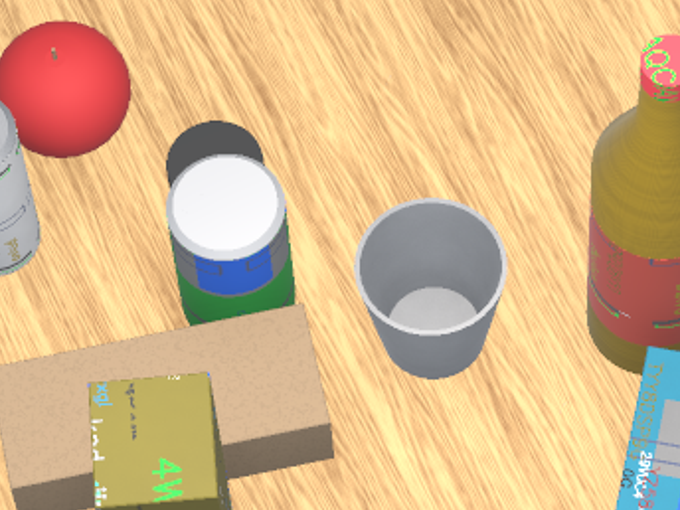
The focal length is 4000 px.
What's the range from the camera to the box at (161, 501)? About 6.7 ft
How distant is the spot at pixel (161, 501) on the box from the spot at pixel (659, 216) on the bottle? About 1 ft
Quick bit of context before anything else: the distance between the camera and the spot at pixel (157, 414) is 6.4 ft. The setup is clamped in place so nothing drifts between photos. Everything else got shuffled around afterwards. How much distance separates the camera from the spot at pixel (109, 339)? About 7.2 ft
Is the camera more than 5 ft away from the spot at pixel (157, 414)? Yes
